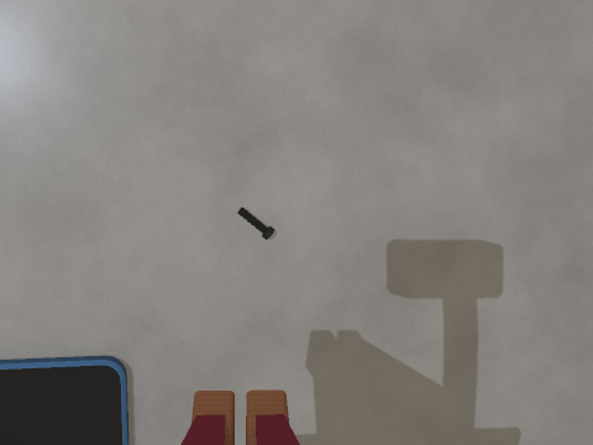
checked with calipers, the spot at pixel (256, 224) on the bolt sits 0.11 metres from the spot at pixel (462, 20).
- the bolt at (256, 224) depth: 0.199 metres
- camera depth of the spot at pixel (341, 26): 0.199 metres
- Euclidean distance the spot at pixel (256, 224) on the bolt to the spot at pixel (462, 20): 0.11 metres
